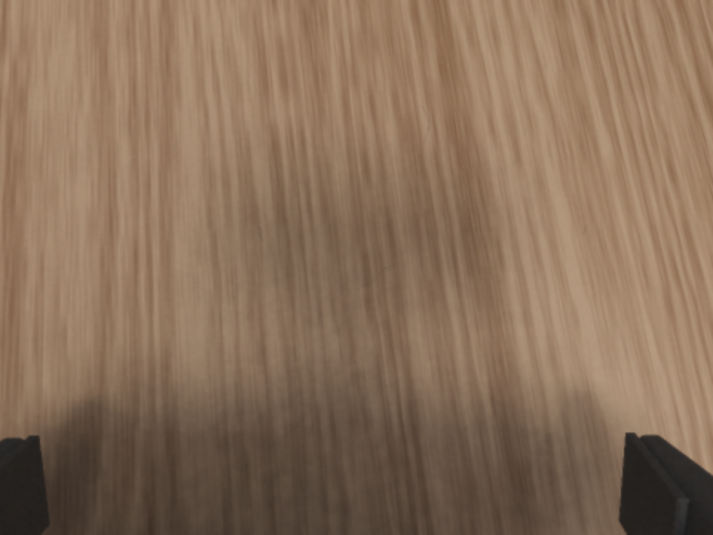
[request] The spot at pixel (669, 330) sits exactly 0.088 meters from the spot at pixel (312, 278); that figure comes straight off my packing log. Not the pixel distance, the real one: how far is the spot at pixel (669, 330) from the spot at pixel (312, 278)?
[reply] 0.088 meters
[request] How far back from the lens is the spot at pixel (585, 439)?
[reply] 0.153 meters
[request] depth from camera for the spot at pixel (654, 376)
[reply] 0.157 meters
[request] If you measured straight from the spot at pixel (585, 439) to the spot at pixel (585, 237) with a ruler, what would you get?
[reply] 0.05 meters
